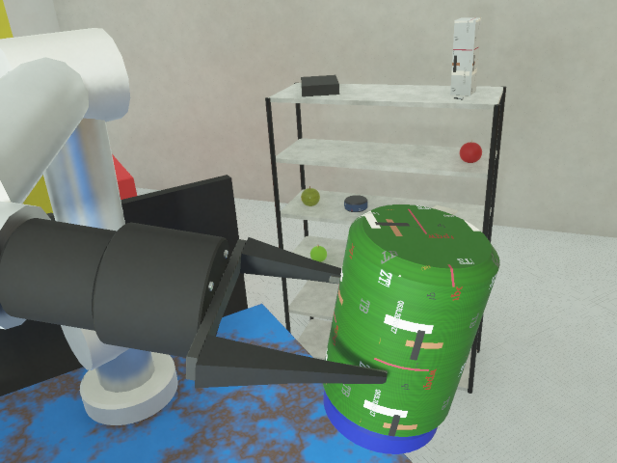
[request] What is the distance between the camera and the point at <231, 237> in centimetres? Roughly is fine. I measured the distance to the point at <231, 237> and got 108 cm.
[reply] 108 cm
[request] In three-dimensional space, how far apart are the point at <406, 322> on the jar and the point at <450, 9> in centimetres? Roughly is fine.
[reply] 321 cm
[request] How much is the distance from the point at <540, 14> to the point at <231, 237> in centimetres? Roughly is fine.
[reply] 264 cm
